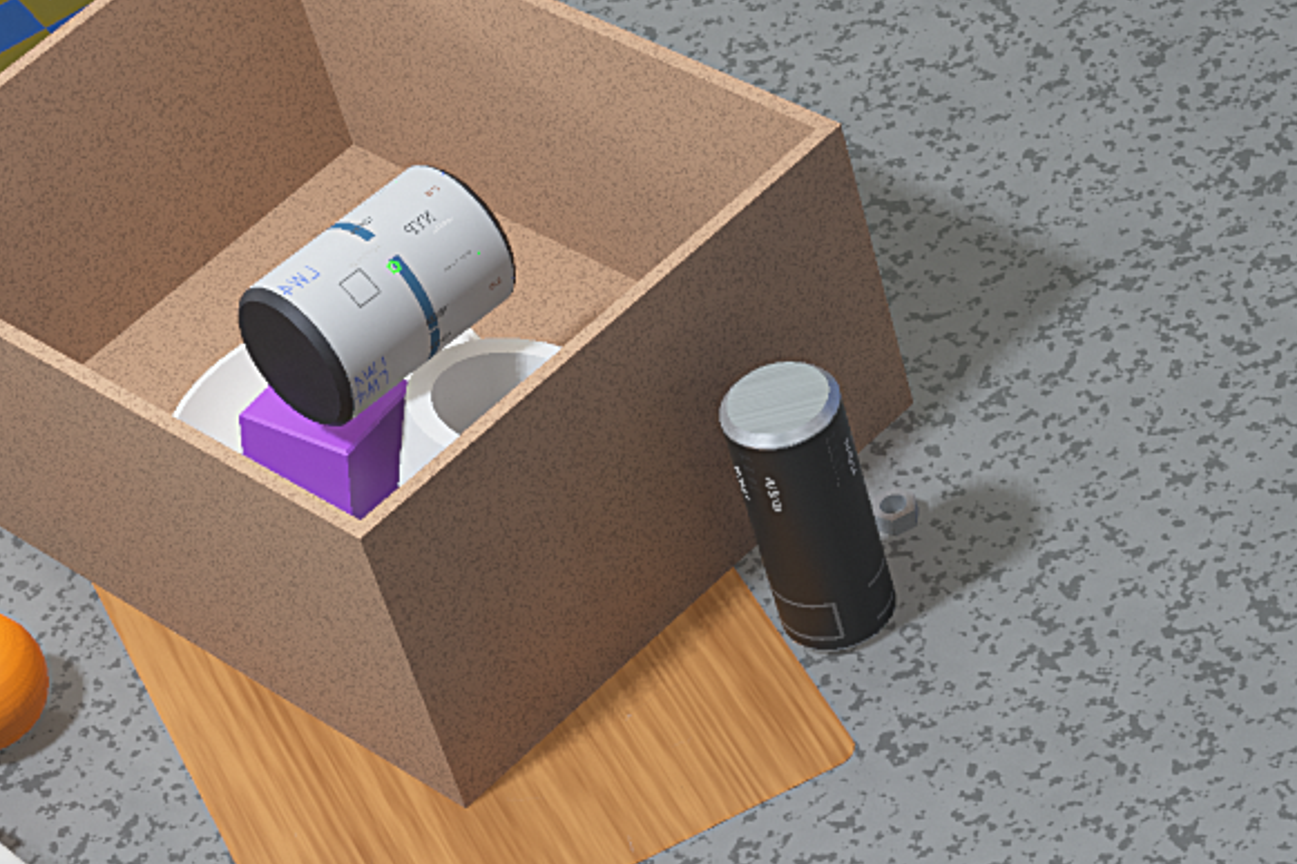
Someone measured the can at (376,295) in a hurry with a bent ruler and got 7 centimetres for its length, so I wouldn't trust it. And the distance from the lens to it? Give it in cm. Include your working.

Real span ~ 12.5 cm
Edge pixels: (267, 378), (490, 211)
Span in the image = sqrt((490 - 267)**2 + (378 - 211)**2) = 279 px
Focal length ~ 4430 px
Depth = focal length * real span / span in the image = 4430 * 12.5 / 279 = 198.5 cm
